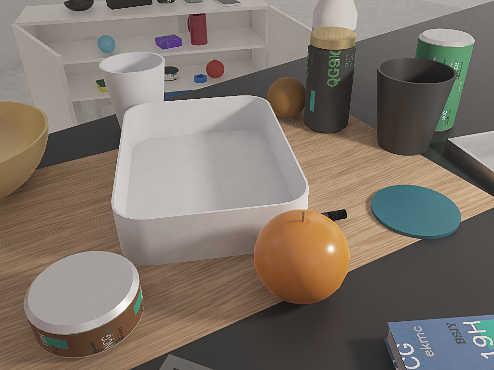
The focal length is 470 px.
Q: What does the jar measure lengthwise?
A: 0.136 metres
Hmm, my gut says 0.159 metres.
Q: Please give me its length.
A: 0.136 metres
